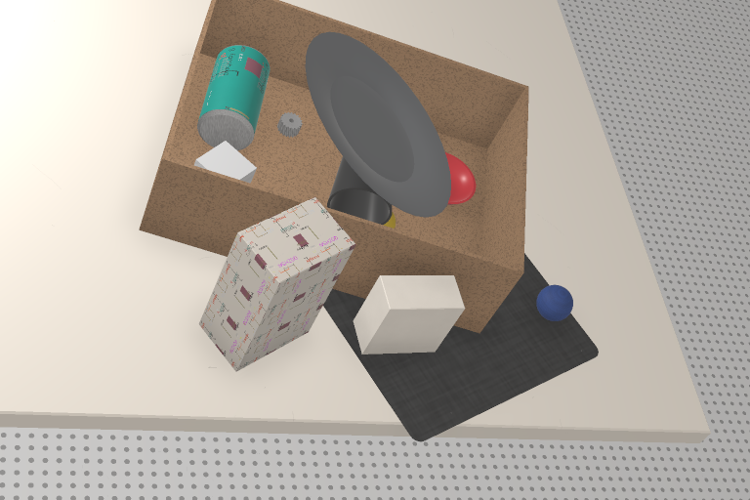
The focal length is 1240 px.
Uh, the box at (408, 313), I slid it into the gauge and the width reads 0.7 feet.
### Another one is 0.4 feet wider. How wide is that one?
Going by the figure you gave, it's 1.1 feet.

